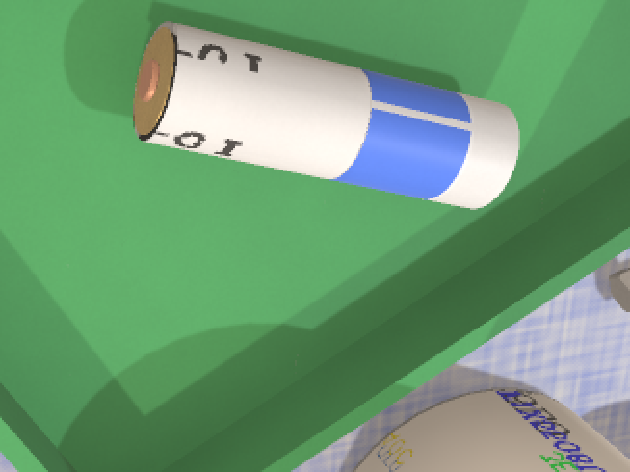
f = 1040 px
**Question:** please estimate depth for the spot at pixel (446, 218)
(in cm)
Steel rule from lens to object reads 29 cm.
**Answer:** 29

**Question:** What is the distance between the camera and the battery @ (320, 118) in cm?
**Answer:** 23.5

